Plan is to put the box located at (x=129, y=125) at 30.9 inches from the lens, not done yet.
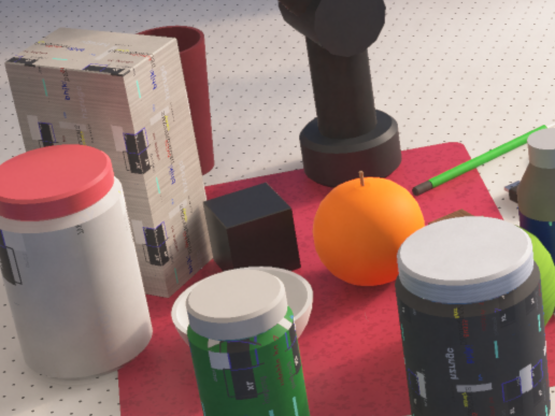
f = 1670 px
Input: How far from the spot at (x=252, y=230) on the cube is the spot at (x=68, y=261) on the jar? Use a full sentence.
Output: The distance from the spot at (x=68, y=261) on the jar to the spot at (x=252, y=230) on the cube is 6 inches.
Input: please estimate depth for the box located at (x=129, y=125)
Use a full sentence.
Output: The depth of the box located at (x=129, y=125) is 42.3 inches.
